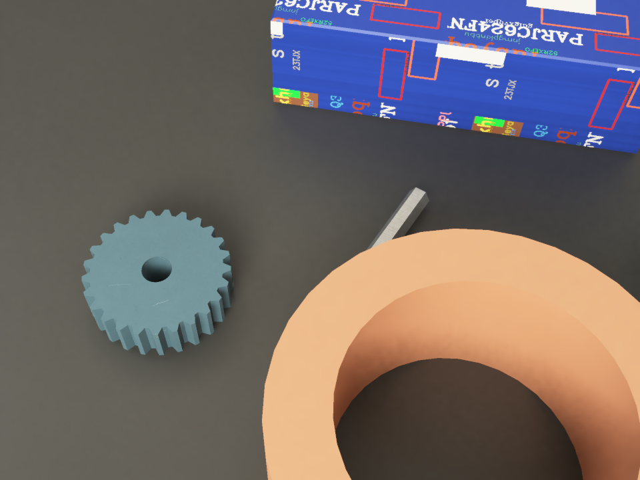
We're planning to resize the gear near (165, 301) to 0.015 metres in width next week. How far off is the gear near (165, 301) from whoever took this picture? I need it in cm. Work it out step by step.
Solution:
Physical size ~ 4.7 cm
Edges: (91, 311), (229, 252)
Size in the image = sqrt((229 - 91)**2 + (311 - 252)**2) = 150 px
Focal length ~ 810 px
Distance from the camera = focal length * physical size / size in the image = 810 * 4.7 / 150 = 25.4 cm
